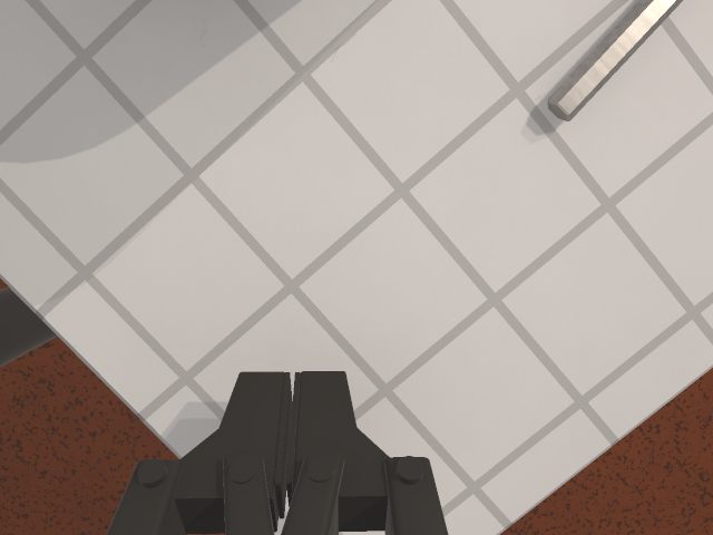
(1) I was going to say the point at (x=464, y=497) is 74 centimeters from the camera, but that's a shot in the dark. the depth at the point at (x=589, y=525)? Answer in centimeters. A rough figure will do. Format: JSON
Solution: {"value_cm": 96}
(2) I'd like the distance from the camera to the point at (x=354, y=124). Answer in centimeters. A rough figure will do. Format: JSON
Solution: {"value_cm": 12}
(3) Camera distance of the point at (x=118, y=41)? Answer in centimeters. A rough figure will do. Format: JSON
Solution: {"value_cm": 12}
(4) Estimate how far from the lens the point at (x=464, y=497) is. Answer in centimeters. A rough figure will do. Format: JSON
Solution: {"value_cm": 14}
